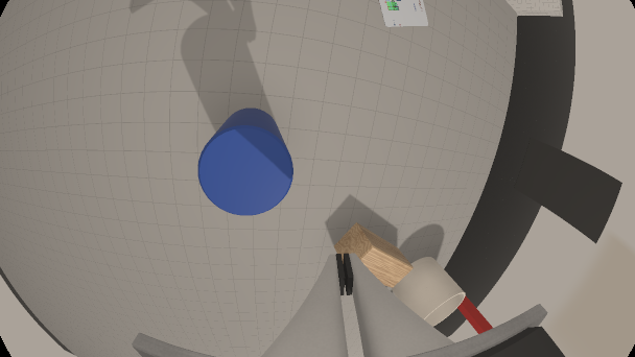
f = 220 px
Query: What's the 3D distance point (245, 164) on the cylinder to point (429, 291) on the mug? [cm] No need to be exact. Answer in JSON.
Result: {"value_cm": 30}
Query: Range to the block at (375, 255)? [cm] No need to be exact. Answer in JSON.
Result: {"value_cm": 21}
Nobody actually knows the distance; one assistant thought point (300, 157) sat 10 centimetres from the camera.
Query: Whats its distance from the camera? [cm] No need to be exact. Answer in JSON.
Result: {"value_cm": 19}
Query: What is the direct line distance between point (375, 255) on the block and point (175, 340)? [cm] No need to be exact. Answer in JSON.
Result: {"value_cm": 39}
